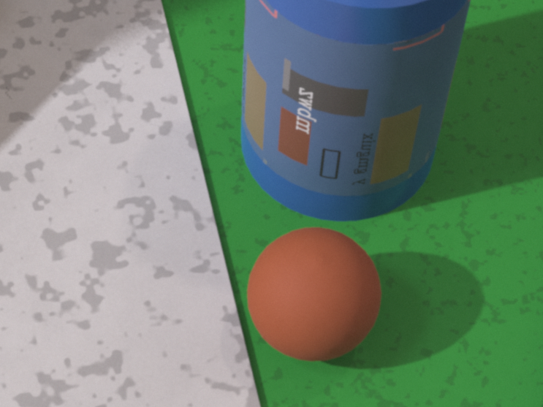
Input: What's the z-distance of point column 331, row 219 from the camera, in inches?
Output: 17.5 inches from the camera.
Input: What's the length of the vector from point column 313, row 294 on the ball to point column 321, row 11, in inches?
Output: Approximately 3.2 inches.
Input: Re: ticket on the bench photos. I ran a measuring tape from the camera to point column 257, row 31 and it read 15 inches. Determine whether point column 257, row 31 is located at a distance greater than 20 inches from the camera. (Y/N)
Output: N
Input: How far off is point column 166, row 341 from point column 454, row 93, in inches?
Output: Straight line: 5.3 inches.
